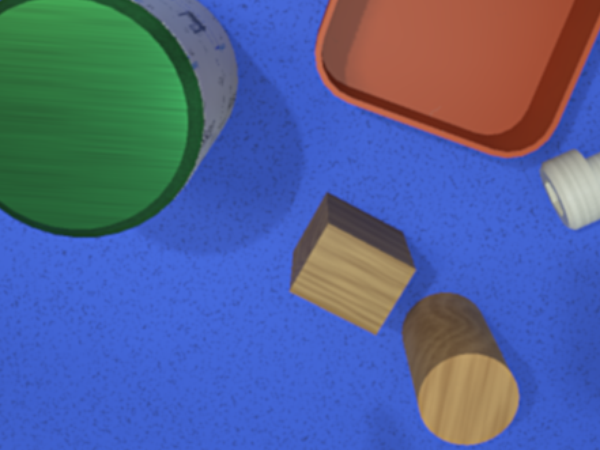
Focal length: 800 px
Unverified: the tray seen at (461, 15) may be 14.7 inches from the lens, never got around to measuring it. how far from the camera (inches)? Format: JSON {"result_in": 12.6}
